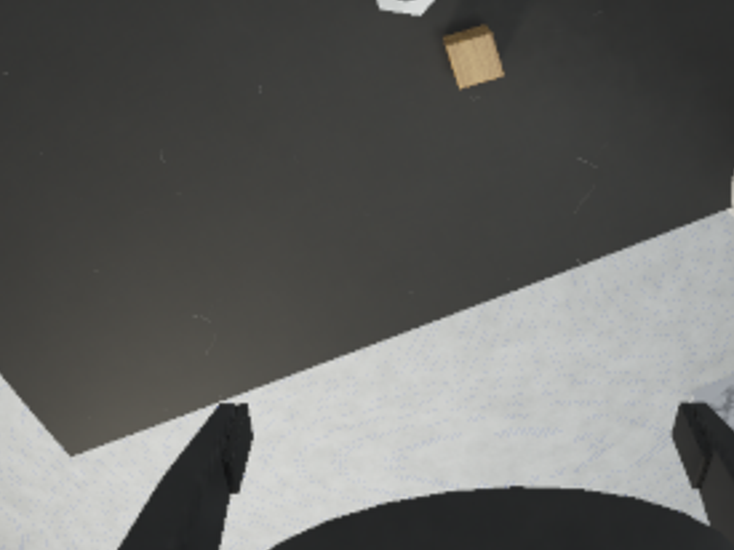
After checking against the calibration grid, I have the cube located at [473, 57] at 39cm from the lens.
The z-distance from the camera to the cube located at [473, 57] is 39cm.
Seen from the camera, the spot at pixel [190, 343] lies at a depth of 52.2cm.
